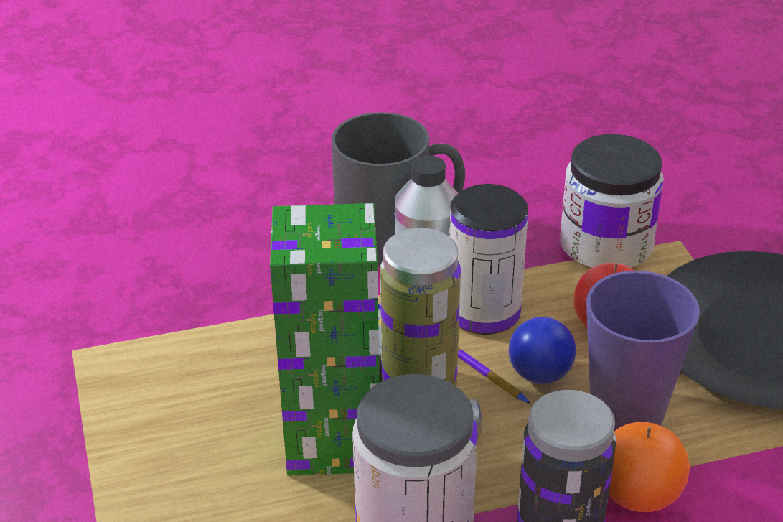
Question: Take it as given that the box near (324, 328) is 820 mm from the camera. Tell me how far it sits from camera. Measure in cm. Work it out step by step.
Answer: Depth ≈ 82.0 cm (from the question)
So the depth is 82.0 cm.
